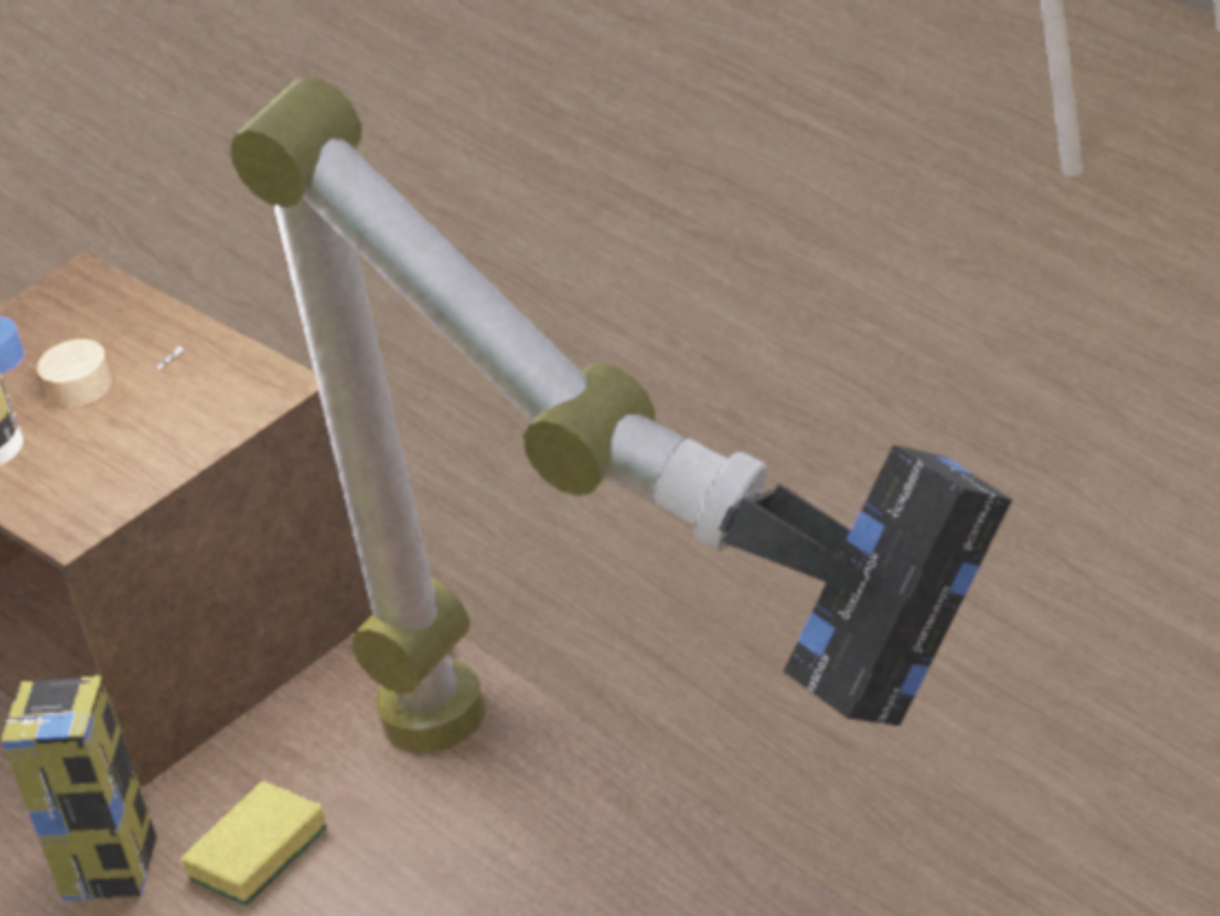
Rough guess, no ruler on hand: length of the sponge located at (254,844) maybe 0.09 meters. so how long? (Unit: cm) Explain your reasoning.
Depth ≈ 321.9 cm
Endpoints: (207, 887), (300, 800)
Apparent size = √((300 − 207)² + (887 − 800)²) = 127 px
Focal length ≈ 3780 px
Real size = depth × apparent size / focal length = 321.9 × 127 / 3780 = 10.8 cm
